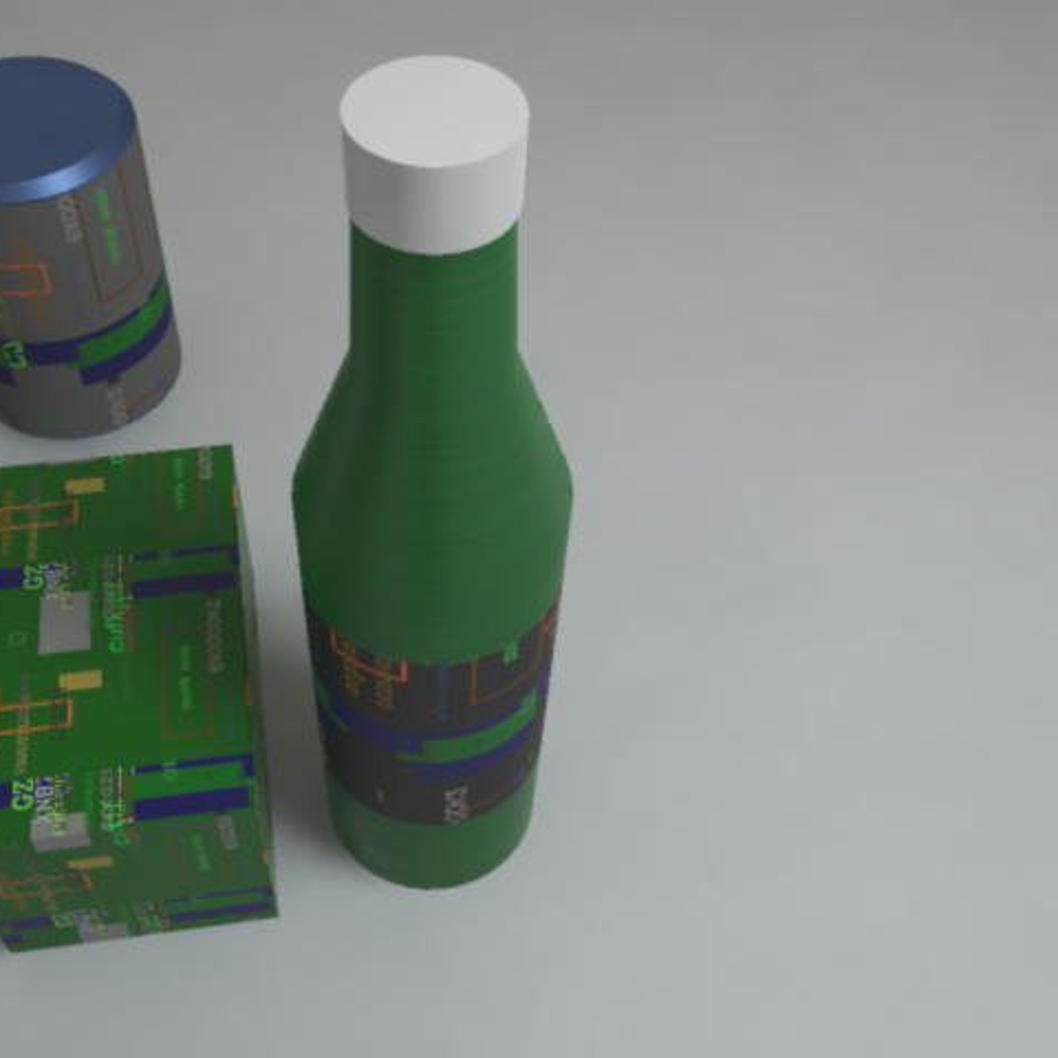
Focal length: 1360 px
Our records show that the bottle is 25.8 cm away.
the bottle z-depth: 25.8 cm
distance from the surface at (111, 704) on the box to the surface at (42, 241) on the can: 15.3 cm
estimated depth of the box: 34.1 cm
